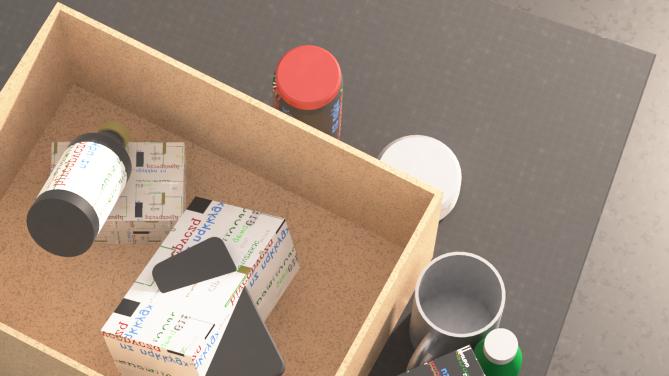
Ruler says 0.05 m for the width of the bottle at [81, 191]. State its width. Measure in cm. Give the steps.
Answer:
Real span = 5.0 cm (given)
Answer: 5.0 cm
